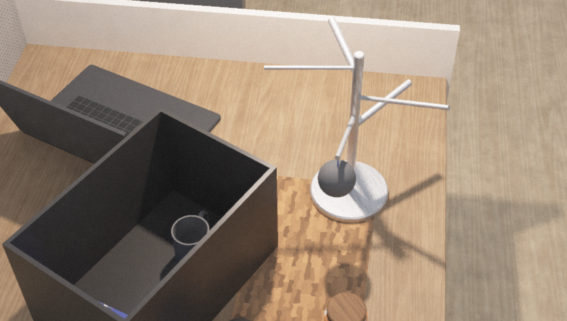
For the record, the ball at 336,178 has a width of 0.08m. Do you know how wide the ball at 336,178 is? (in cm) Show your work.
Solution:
Physical span = 8.0 cm (your figure)
There's nothing to calculate: the width is 8.0 cm.
